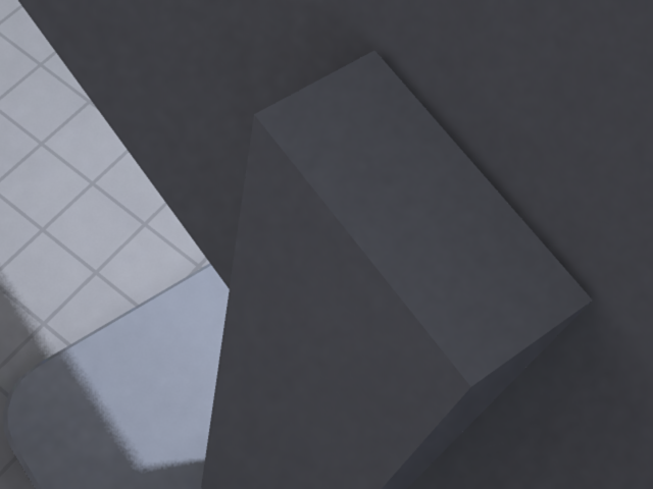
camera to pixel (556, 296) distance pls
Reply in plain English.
It's 0.151 meters away.

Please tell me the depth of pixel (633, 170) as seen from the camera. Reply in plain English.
The depth is 0.132 meters.

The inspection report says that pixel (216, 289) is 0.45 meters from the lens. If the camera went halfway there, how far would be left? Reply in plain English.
That comes to 0.225 meters.

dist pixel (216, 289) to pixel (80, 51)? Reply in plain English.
Straight line: 0.15 meters.

